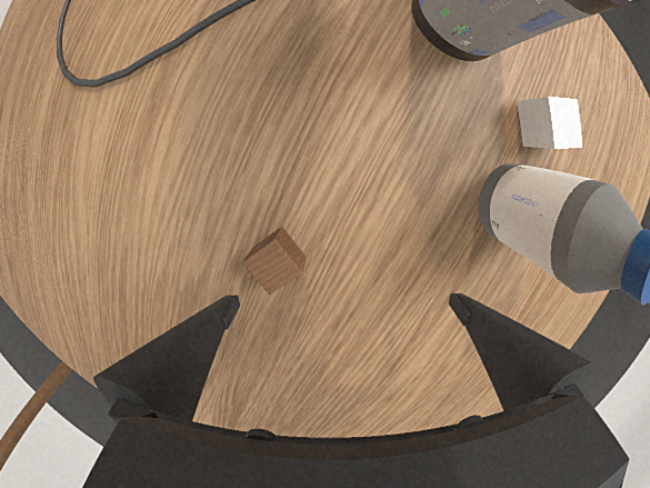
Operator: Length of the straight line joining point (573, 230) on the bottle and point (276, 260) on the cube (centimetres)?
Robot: 15.2
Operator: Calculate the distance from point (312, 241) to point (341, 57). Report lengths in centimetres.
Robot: 11.9
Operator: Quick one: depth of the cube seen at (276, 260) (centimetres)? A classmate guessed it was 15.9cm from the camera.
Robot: 14.6
